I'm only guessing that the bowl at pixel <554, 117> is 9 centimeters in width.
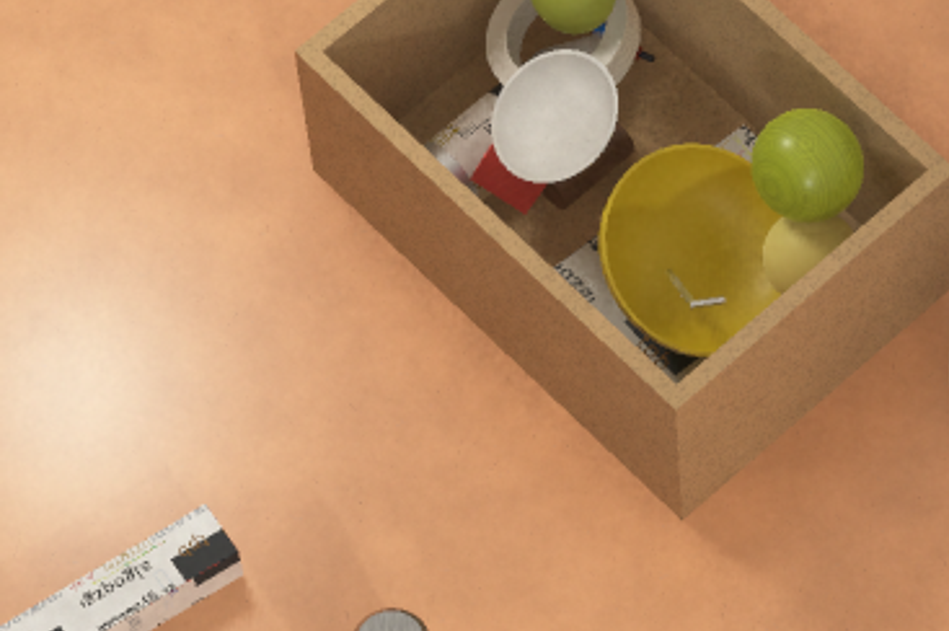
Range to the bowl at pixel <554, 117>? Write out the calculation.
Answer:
Actual span ≈ 8.9 cm
Endpoints: (492, 116), (616, 116)
Span in pixels = 616 − 492 = 124 px
Focal length ≈ 6310 px
Depth = focal length × actual span / span in pixels = 6310 × 8.9 / 124 = 452.9 cm
